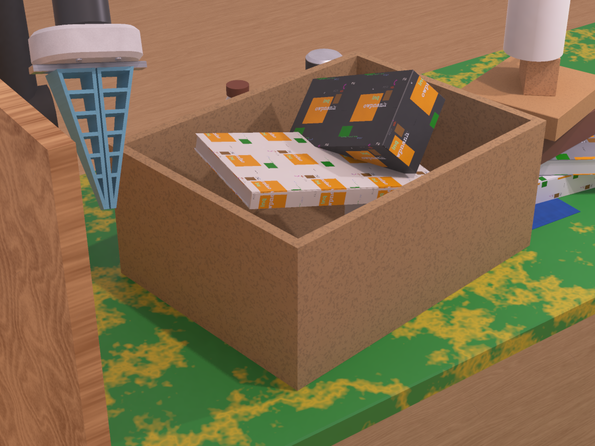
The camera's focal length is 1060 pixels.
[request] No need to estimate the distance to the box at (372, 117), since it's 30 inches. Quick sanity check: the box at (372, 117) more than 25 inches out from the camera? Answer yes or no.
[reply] yes
